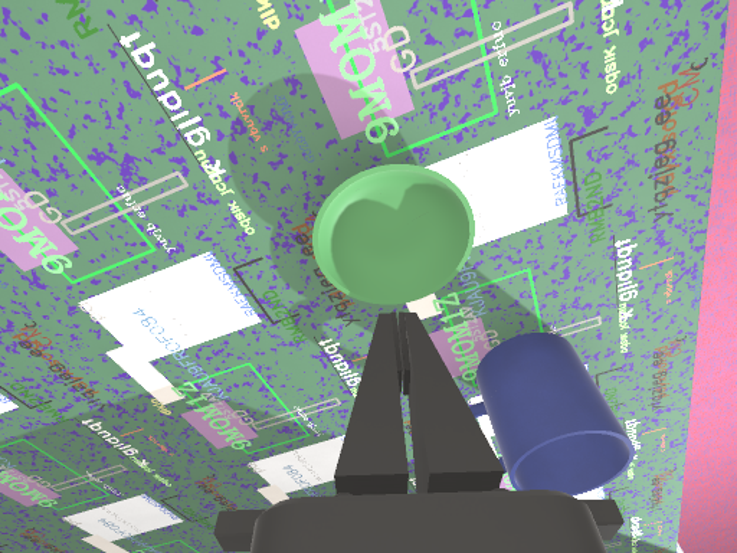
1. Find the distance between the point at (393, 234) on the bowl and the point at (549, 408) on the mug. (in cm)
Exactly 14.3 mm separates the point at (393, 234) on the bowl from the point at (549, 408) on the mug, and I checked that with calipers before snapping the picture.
14.3 mm can't be right. It looks like about 14.3 cm.
